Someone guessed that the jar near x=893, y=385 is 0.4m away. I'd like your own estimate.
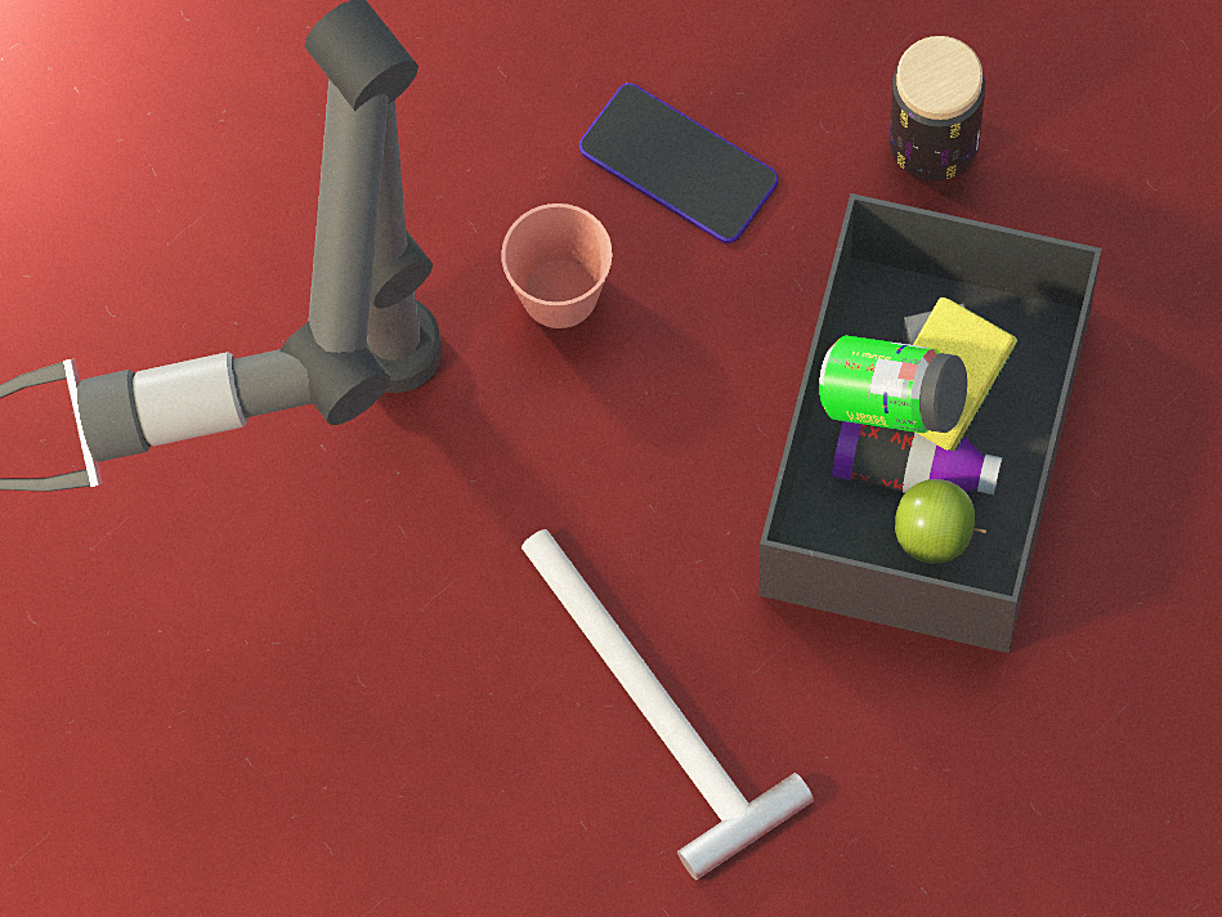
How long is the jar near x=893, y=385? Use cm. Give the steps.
Depth ≈ 405.9 cm
Endpoints: (820, 374), (966, 396)
Apparent size = √((966 − 820)² + (396 − 374)²) = 148 px
Focal length ≈ 5290 px
True size = depth × apparent size ÷ focal length = 405.9 × 148 ÷ 5290 = 11.4 cm
